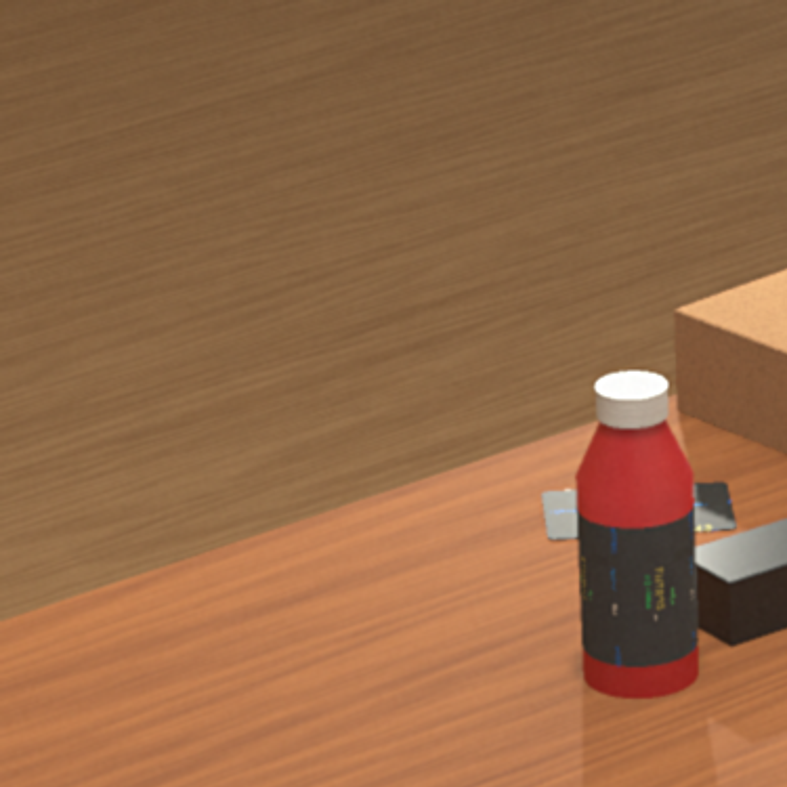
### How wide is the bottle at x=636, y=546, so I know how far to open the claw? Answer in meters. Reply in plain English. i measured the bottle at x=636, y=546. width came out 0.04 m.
0.04 m

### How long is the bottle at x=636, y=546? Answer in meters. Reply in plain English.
It's 0.11 m long.

